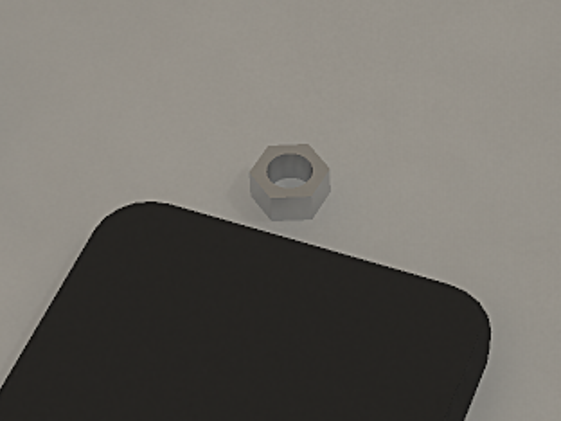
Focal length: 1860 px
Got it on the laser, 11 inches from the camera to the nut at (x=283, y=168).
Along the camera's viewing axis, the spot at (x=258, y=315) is 10 inches out.
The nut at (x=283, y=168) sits 11 inches from the camera.
